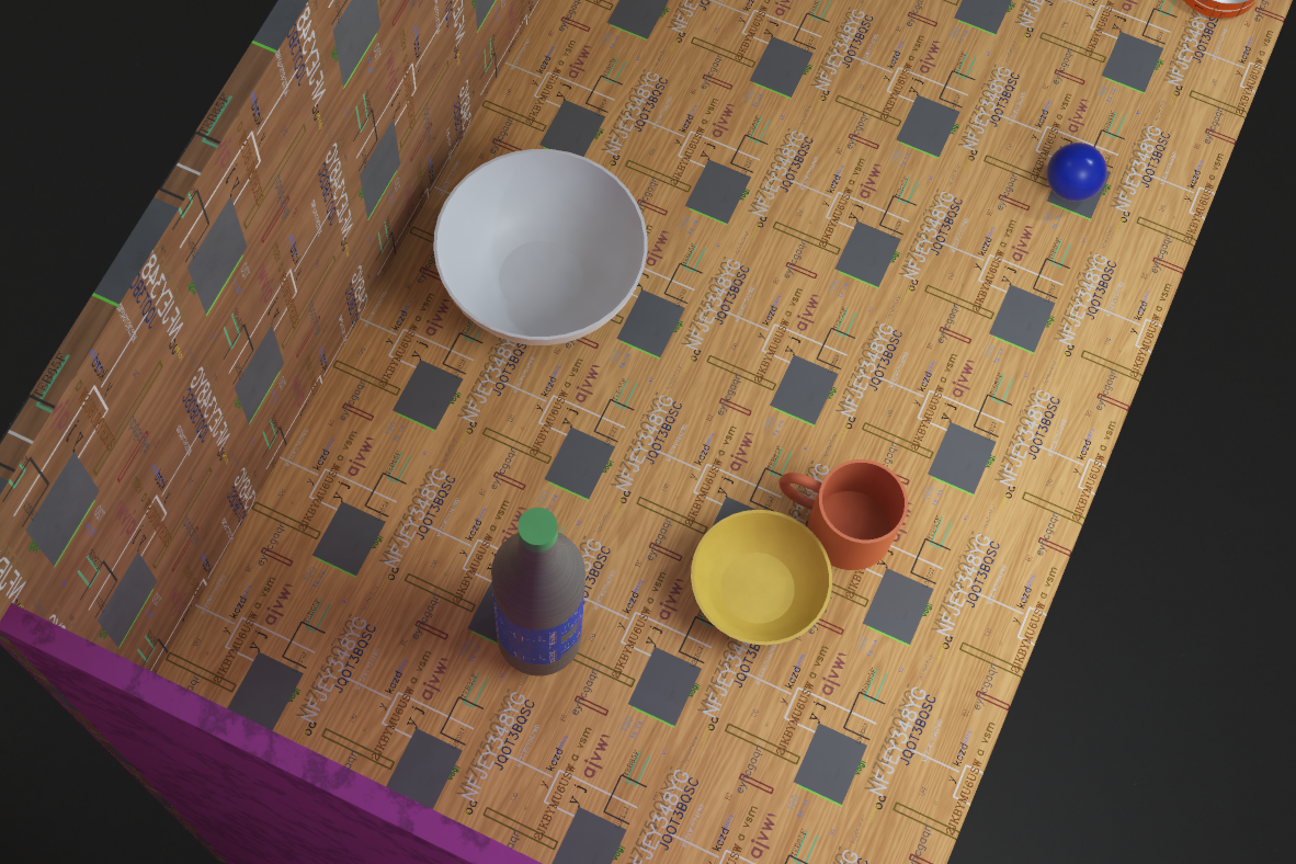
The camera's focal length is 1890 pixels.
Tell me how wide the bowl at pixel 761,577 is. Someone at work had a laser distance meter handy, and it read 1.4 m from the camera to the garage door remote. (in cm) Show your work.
Depth ≈ 169.1 cm
Edges: (691, 577), (831, 577)
Size in pixels = 831 − 691 = 140 px
True size = depth × size in pixels / focal length = 169.1 × 140 / 1890 = 12.5 cm
